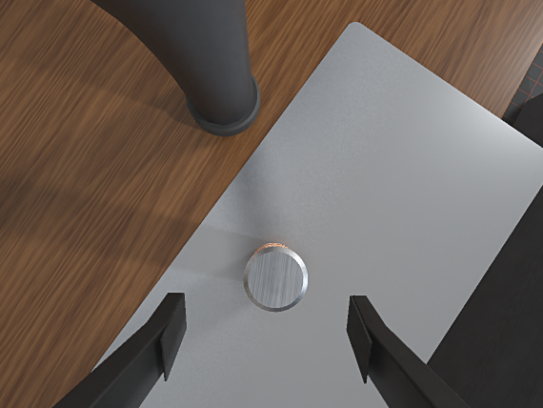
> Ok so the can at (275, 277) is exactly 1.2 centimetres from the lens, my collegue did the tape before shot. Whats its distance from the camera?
Roughly 25.9 centimetres. The 1.2 centimetres figure must have the wrong number or unit.
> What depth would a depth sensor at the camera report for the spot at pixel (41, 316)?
It's roughly 38.5 centimetres from the lens.
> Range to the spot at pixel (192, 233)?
About 39.6 centimetres from the camera.
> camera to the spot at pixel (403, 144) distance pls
I'd say 40.9 centimetres.
